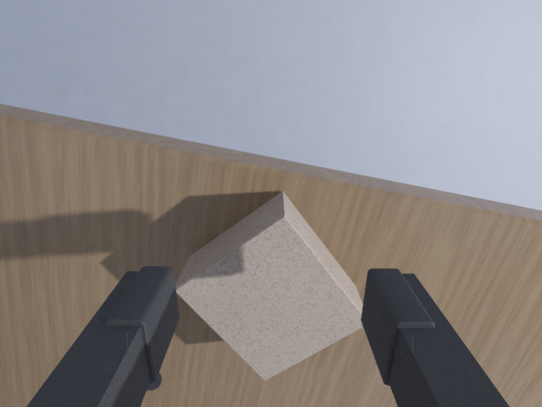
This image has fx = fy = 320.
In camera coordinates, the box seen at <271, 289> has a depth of 6 in.
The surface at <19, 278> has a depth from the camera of 7 in.
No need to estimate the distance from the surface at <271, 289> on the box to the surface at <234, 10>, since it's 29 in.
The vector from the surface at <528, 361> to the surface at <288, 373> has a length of 6 in.
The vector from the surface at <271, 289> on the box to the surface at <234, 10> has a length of 29 in.
